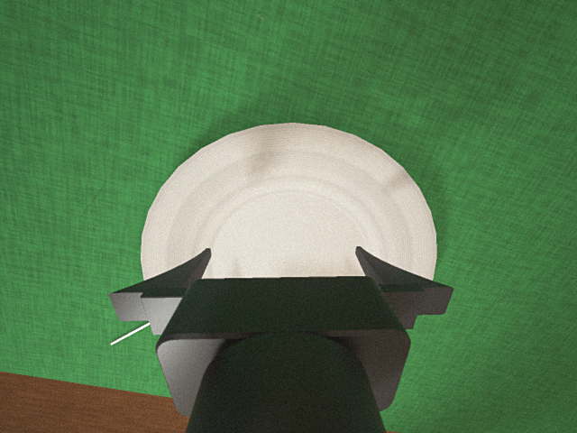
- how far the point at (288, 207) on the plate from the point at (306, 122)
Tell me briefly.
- Approximately 6.7cm.
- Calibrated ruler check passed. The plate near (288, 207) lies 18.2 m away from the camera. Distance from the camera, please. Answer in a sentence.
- That 18.2 m doesn't fit this picture. I'd estimate 18.2cm.
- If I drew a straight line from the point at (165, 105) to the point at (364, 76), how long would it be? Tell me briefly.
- Around 14.3cm, point to point.
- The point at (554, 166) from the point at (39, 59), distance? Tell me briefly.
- Close to 38.9cm.
